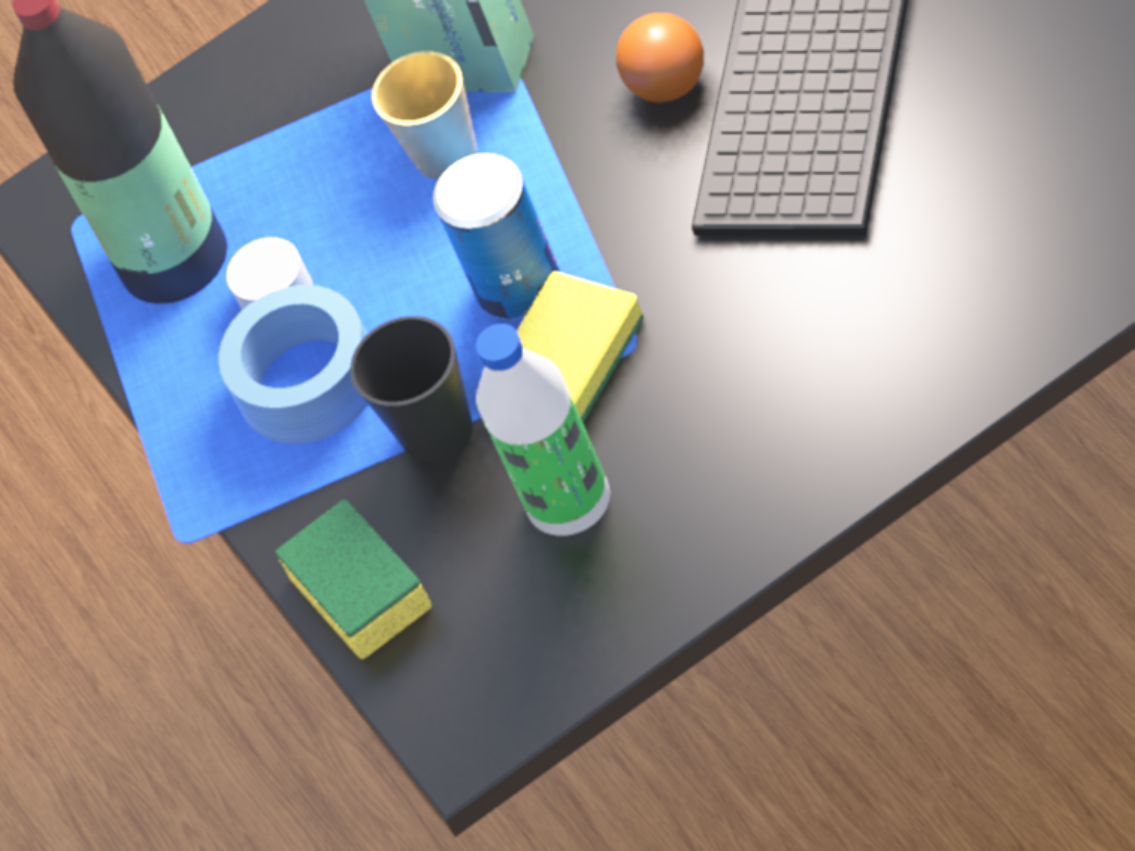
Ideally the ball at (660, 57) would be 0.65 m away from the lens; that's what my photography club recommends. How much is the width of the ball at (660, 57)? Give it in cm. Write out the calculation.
Depth ≈ 296.2 cm
Opposite edges: (617, 57), (704, 57)
Apparent size = 704 - 617 = 87 px
Focal length ≈ 3960 px
Physical size = depth · apparent size / focal length = 296.2 · 87 / 3960 = 6.5 cm
